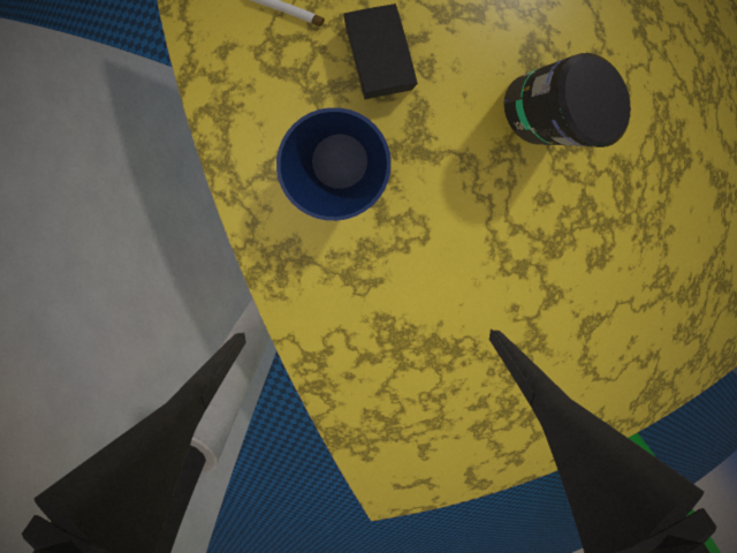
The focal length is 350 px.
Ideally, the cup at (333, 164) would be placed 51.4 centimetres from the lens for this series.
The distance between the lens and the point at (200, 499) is 56.9 centimetres.
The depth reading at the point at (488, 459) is 46.4 centimetres.
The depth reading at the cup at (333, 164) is 31 centimetres.
